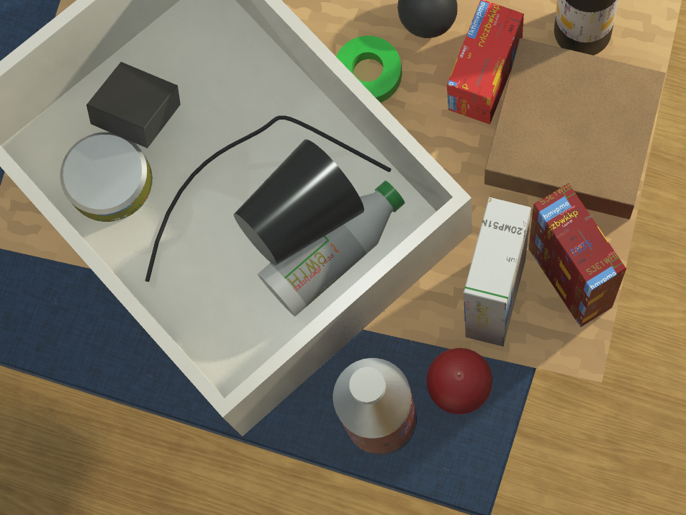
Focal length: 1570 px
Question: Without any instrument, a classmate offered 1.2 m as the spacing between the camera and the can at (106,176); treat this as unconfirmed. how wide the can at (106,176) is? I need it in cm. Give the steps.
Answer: Depth ≈ 153.7 cm
Endpoints: (71, 202), (141, 150)
Size in the image = √((141 - 71)² + (202 - 150)²) = 87 px
Actual size = depth · size in the image / focal length = 153.7 · 87 / 1570 = 8.5 cm
